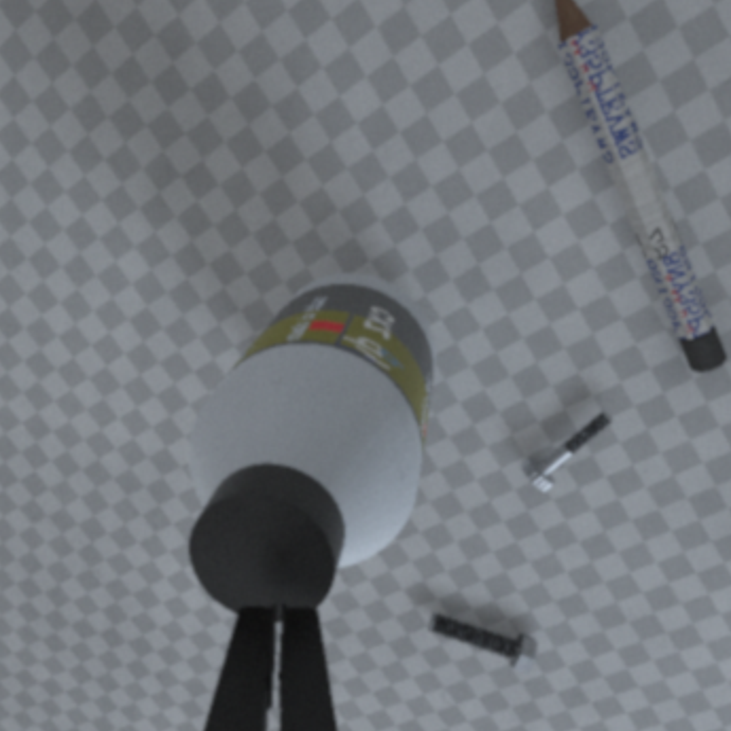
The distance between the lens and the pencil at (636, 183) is 9in.
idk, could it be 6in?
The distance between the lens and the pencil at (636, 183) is 9in.
